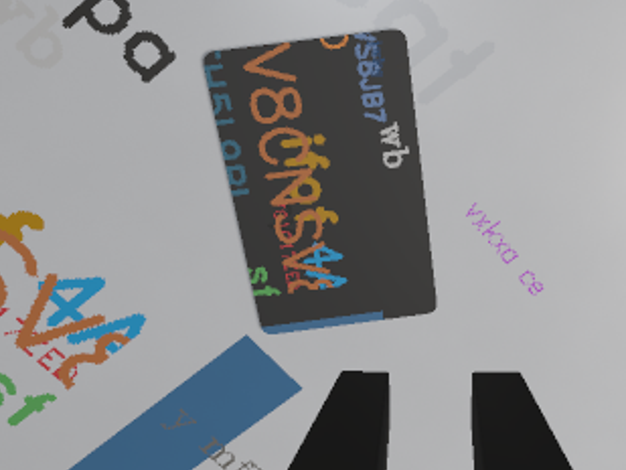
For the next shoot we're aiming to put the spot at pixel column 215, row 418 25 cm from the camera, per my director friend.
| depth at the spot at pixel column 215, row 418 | 25.4 cm. |
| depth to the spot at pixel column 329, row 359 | 24.3 cm. |
